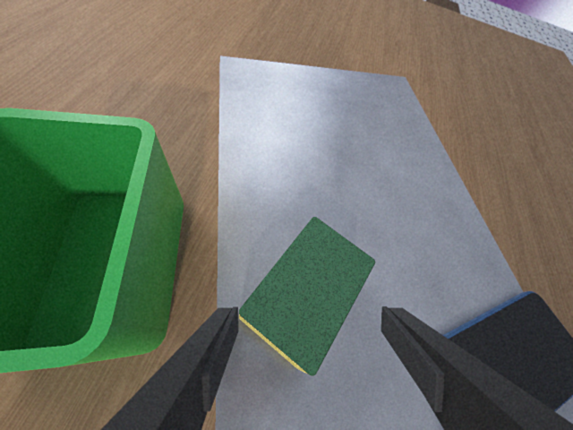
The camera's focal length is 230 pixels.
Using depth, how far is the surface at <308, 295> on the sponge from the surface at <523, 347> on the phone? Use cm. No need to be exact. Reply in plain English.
Somewhere around 20 centimeters.
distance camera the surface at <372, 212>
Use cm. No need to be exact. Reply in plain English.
I'd say 25 centimeters.
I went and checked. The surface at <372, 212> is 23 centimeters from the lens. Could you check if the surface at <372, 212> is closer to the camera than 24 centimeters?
yes
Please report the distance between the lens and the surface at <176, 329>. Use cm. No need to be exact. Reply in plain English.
The camera is 16 centimeters from the surface at <176, 329>.
